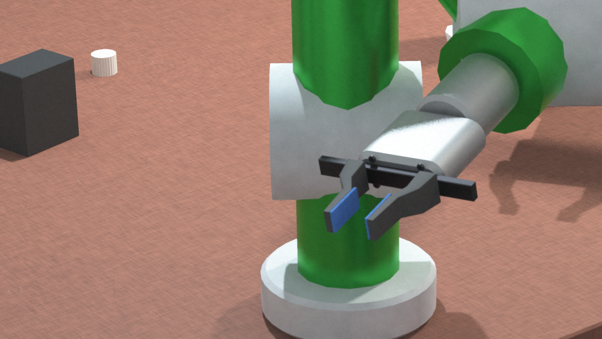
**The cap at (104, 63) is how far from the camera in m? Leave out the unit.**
2

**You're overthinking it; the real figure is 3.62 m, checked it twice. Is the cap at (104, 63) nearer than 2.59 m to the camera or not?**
No.

